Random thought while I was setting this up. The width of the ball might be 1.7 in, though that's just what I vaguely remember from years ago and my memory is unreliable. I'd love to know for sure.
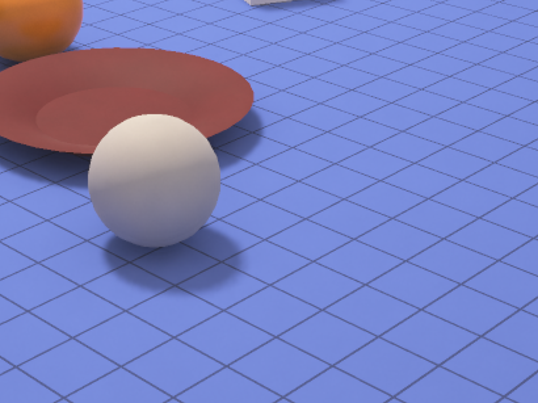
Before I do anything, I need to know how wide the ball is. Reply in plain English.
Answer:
My estimate is 2.2 in.
